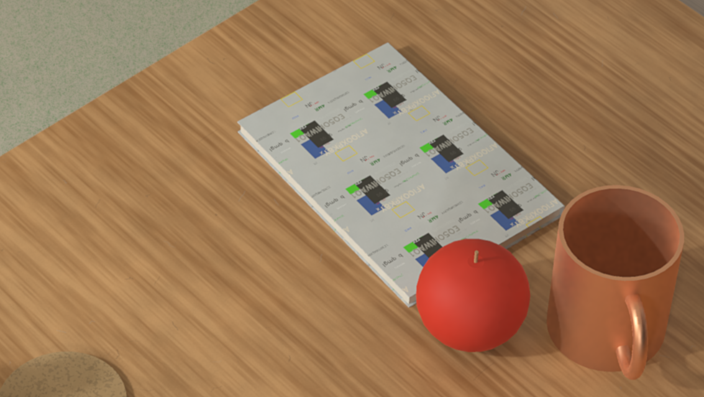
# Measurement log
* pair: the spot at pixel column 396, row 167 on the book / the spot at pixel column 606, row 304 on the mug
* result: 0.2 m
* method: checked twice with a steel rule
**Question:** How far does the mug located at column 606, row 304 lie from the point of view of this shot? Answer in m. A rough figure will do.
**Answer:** about 1.2 m

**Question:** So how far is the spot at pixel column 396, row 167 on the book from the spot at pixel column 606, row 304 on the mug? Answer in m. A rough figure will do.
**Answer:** 0.2 m

